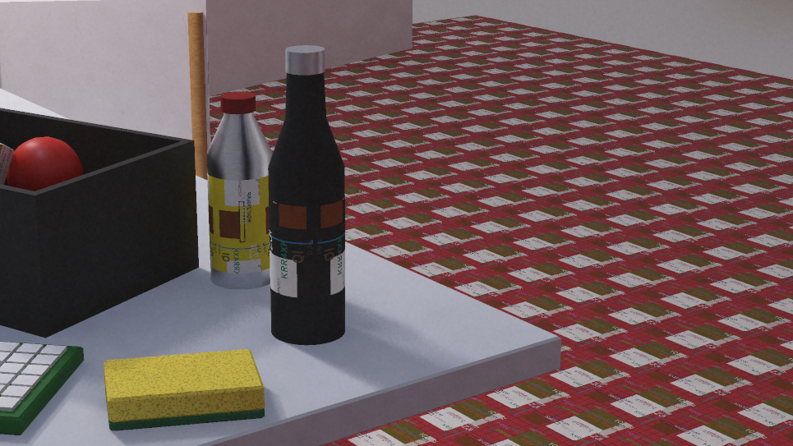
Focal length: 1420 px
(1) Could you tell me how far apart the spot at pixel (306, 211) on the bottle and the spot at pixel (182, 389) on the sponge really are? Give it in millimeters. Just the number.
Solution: 183
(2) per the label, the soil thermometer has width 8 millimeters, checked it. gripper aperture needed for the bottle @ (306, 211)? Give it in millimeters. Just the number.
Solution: 59
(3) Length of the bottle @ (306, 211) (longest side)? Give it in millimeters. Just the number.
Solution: 235
